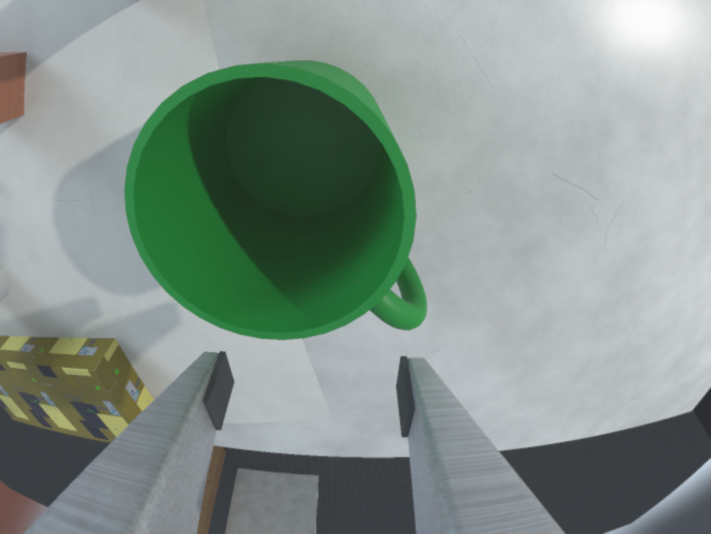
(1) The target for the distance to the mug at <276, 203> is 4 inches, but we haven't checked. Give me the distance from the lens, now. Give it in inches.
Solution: Approx. 7 inches.
